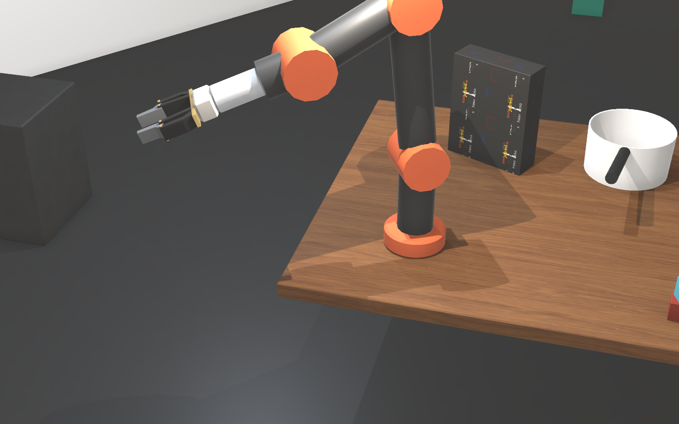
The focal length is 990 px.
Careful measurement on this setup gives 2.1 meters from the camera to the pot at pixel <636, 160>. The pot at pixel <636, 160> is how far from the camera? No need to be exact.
2.1 meters
